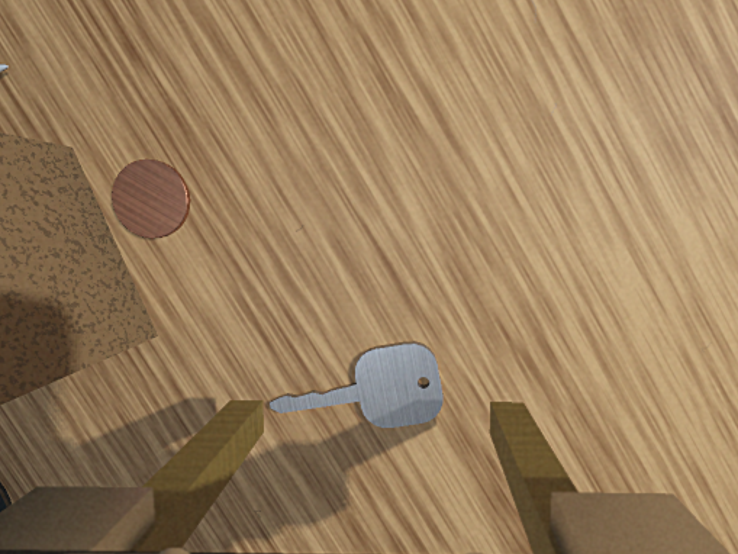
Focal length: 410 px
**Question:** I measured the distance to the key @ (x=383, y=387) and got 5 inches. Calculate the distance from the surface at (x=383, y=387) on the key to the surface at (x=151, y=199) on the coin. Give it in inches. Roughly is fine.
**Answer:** 4

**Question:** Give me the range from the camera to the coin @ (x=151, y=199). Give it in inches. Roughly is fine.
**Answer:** 5

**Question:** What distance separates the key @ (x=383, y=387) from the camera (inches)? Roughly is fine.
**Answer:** 5

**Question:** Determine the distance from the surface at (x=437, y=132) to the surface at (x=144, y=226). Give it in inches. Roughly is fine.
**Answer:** 4

